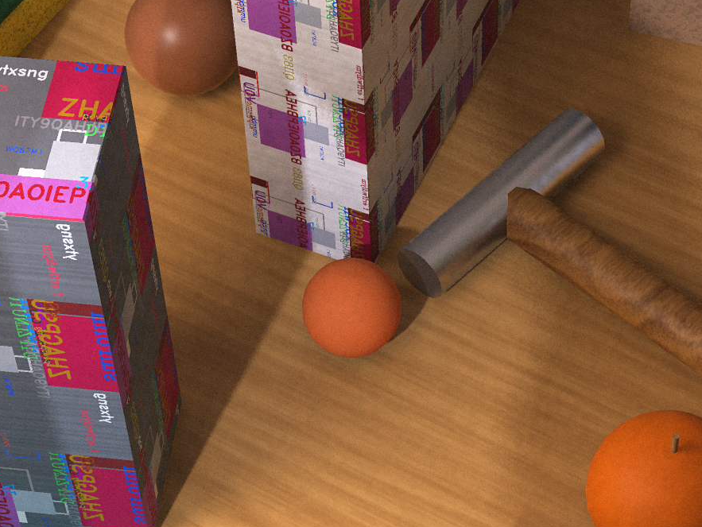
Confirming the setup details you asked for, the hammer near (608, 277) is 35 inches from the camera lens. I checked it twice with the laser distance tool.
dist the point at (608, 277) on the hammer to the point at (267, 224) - 5.6 inches
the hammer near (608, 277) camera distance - 35 inches
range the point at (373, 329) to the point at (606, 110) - 6.6 inches
